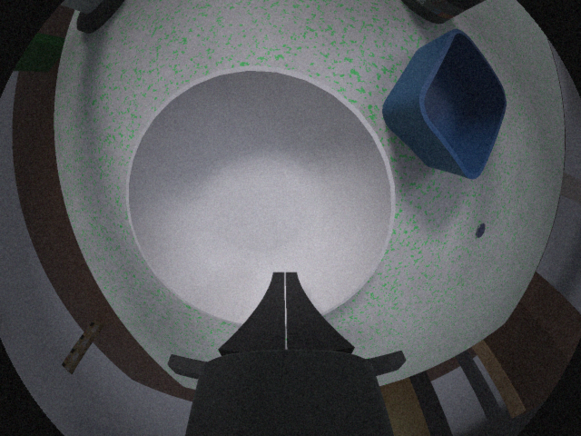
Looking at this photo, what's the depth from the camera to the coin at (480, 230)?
About 15.6 centimetres.
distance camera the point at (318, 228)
About 14.7 centimetres.
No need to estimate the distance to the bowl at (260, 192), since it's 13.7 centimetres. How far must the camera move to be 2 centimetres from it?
11.7 centimetres.
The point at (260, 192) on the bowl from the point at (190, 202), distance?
About 5.5 centimetres.
